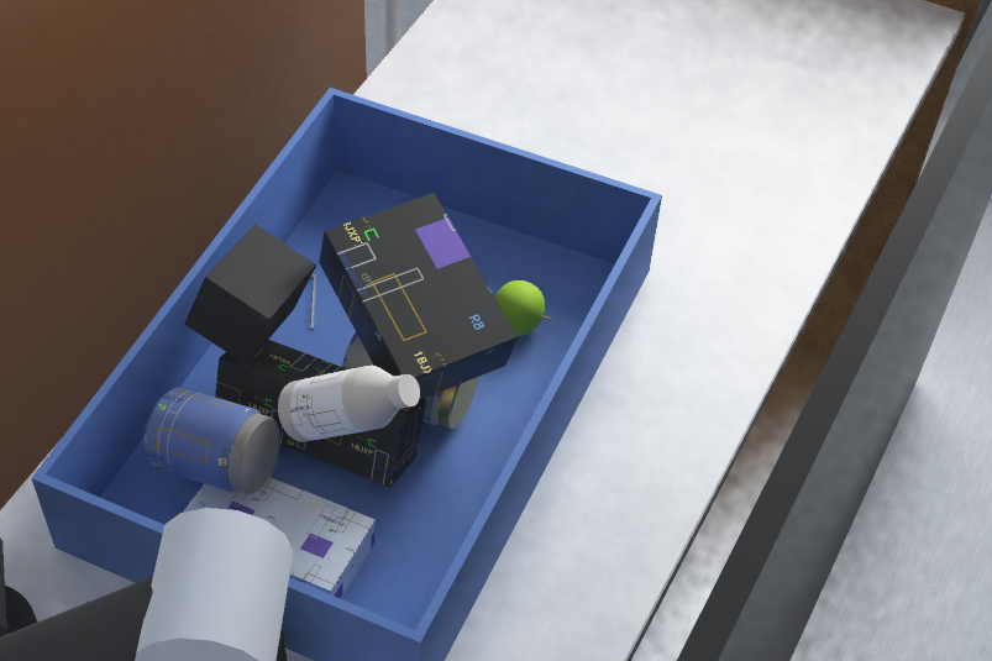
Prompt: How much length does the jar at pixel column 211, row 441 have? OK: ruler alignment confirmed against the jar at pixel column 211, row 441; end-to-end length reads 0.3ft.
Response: 0.3ft

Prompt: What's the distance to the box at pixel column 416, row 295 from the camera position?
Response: around 3.6ft

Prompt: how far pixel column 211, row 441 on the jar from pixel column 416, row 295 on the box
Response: around 0.6ft

